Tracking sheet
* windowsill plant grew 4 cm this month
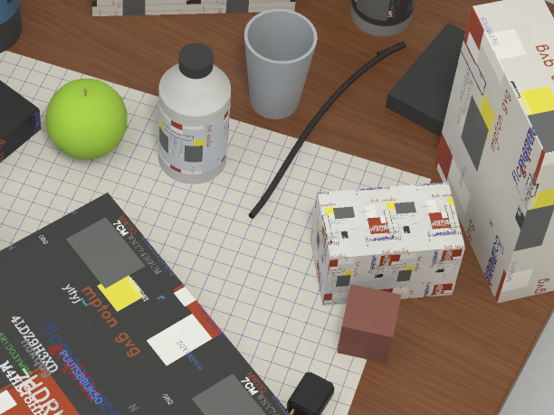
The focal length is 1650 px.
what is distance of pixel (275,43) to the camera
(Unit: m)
1.54 m
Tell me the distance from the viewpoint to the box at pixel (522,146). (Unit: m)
1.32 m
